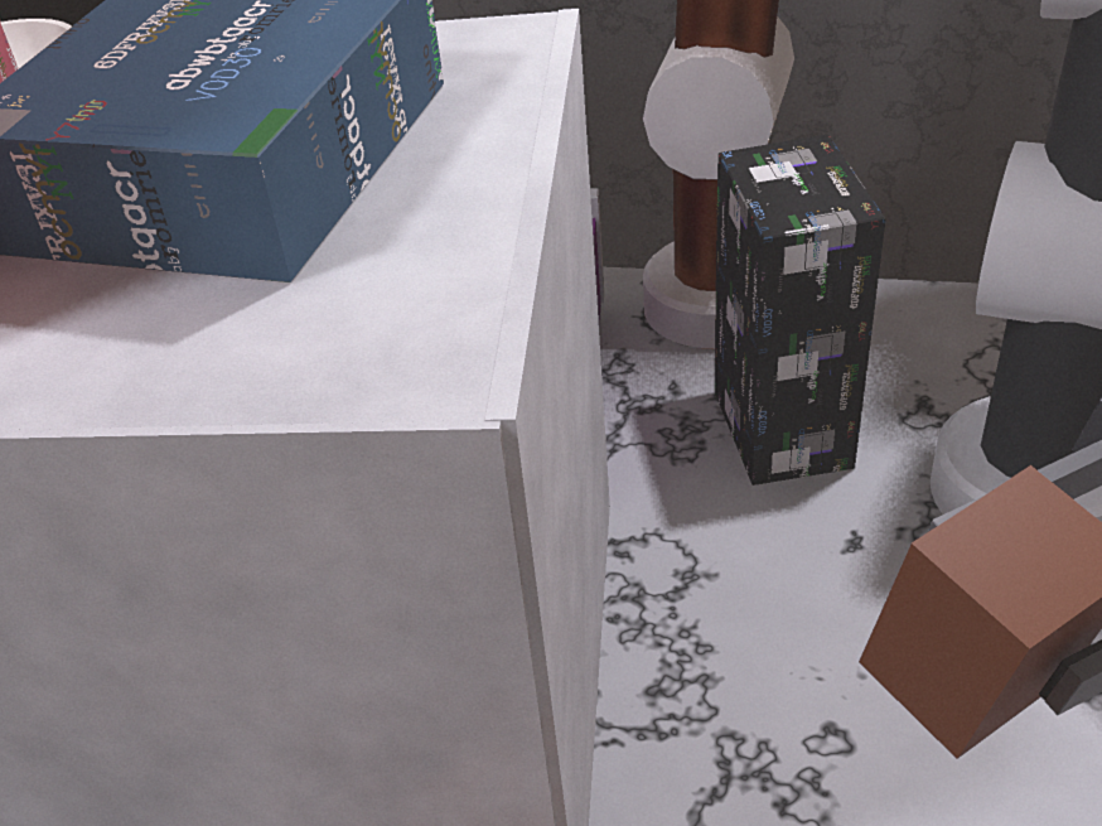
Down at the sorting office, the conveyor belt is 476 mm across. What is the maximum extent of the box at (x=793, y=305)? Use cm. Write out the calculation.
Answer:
Distance ≈ 71.9 cm
Opposite edges: (796, 476), (802, 138)
Size in pixels = √((802 − 796)² + (476 − 138)²) = 338 px
Focal length ≈ 1250 px
True size = distance × size in pixels / focal length = 71.9 × 338 / 1250 = 19.4 cm
